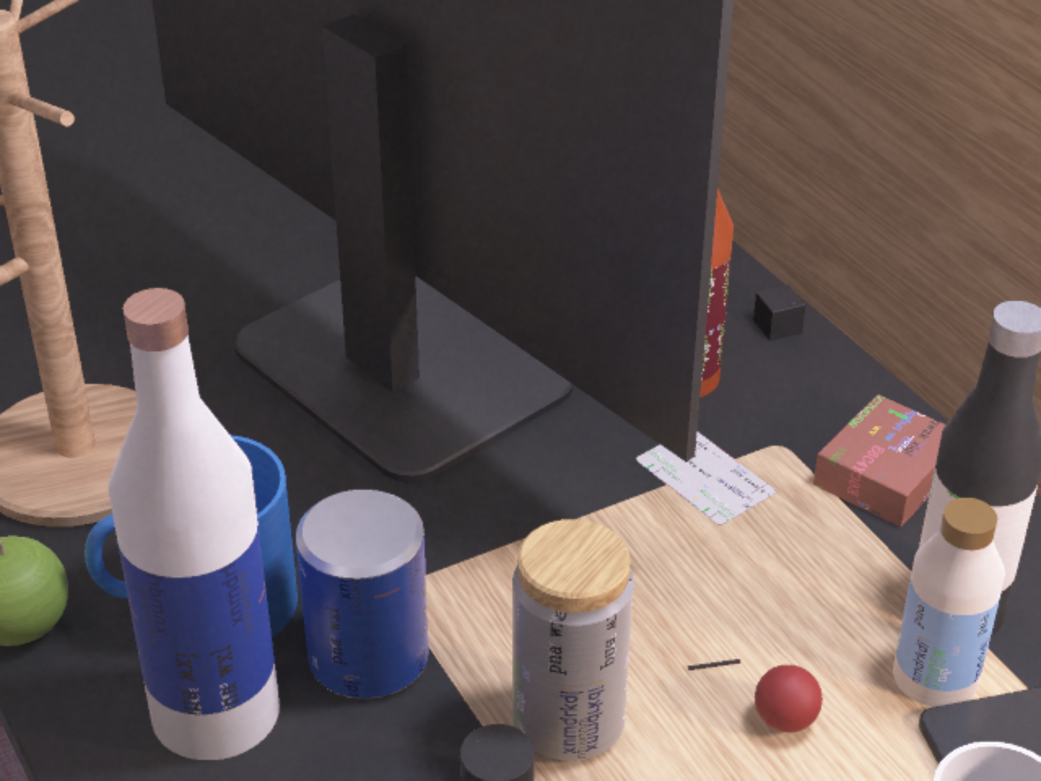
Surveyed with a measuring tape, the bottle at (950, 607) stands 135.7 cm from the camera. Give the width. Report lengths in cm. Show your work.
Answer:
Depth ≈ 135.7 cm, as given
Edges: (908, 592), (996, 611)
Span in pixels = sqrt((996 - 908)^2 + (611 - 592)^2) = 90 px
Focal length ≈ 1830 px
True span = depth * span in pixels / focal length = 135.7 * 90 / 1830 = 6.7 cm
